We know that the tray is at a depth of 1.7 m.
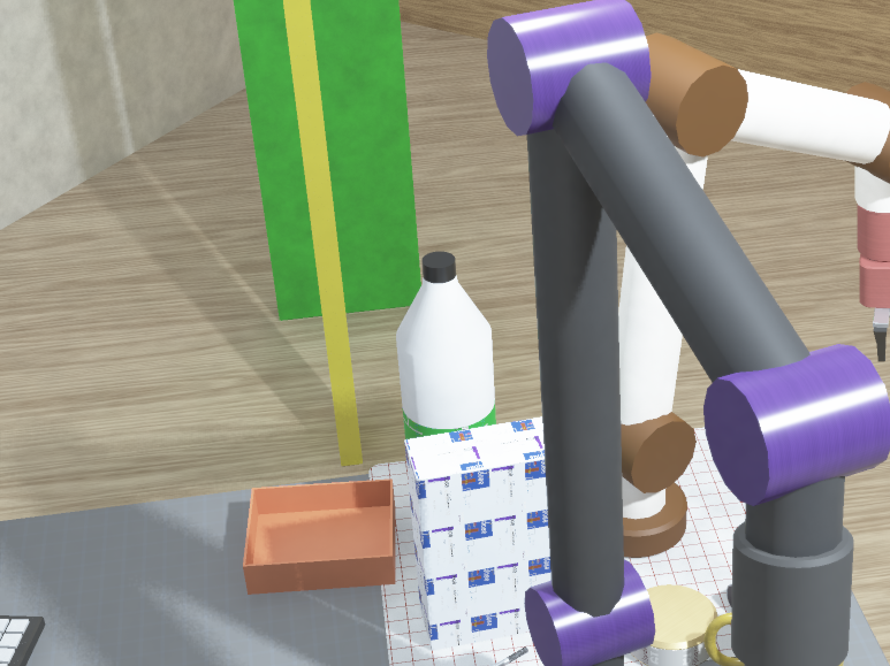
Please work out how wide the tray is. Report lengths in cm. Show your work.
Distance from the camera = 170.0 cm, as given
Opposite edges: (246, 541), (394, 531)
Apparent size = √((394 - 246)² + (541 - 531)²) = 148 px
Focal length ≈ 1550 px
Real size = distance from the camera · apparent size / focal length = 170.0 · 148 / 1550 = 16.2 cm
